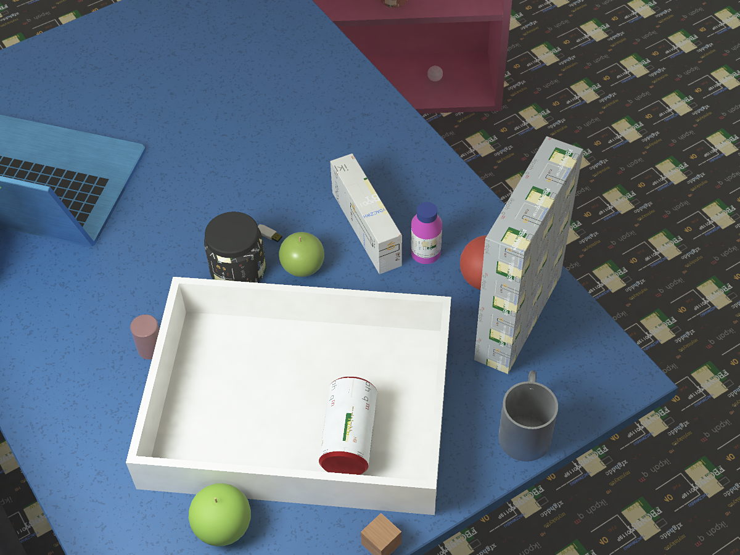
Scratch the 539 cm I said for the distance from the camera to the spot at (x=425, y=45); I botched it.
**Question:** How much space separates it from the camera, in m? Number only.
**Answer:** 3.12

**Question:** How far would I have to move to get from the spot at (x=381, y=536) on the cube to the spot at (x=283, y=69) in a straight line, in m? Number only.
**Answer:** 0.91

